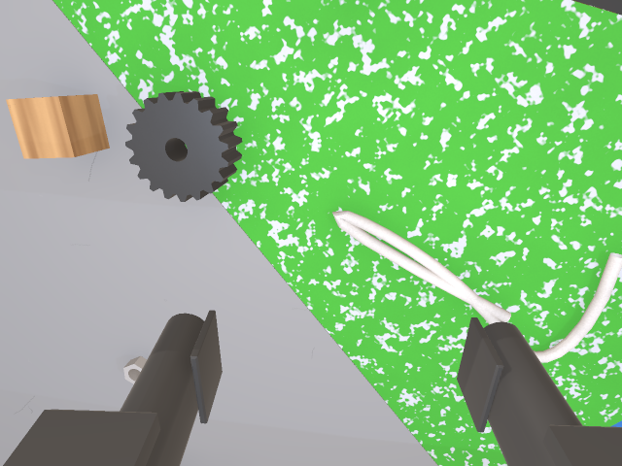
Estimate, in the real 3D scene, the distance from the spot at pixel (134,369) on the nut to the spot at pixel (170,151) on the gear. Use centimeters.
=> 16.1 cm.
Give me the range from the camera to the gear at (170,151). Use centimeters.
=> 19.7 cm.
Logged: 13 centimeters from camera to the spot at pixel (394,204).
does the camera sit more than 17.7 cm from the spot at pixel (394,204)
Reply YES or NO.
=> NO.
